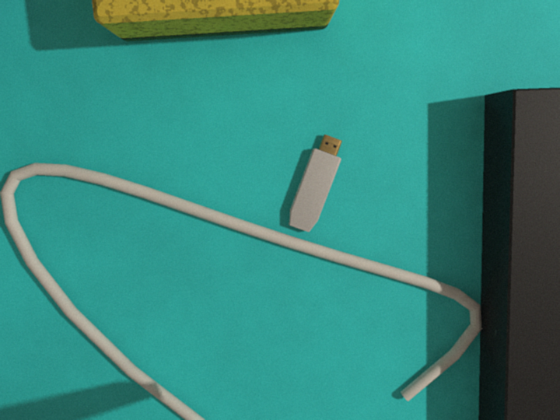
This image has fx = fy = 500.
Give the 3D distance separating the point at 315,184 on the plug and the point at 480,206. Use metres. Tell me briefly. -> Roughly 0.074 m.
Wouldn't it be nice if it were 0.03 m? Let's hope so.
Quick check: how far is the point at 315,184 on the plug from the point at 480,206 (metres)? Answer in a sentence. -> I'd say 0.074 m.
